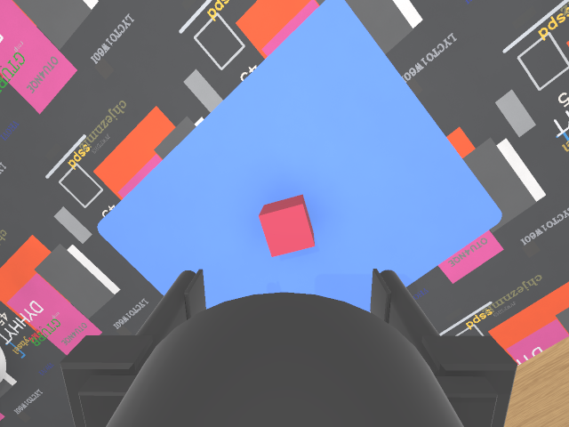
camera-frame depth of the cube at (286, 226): 0.243 m
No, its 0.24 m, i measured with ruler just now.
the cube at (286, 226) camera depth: 0.24 m
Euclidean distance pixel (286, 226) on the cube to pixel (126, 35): 0.188 m
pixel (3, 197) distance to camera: 0.284 m
